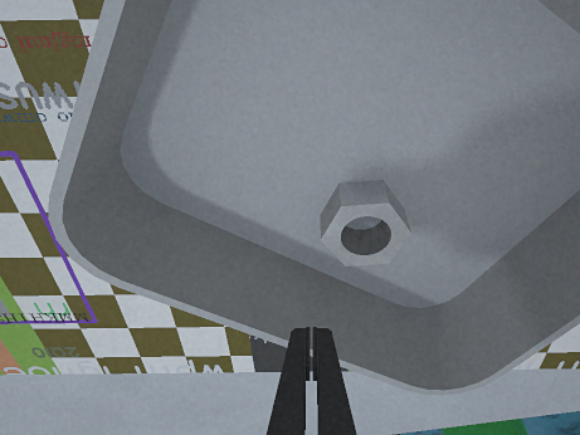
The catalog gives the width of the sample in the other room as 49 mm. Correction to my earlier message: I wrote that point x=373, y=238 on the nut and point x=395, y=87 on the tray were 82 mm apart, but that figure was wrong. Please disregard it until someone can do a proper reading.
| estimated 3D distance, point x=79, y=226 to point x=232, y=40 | 81 mm |
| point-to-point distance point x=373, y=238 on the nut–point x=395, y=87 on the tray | 66 mm |
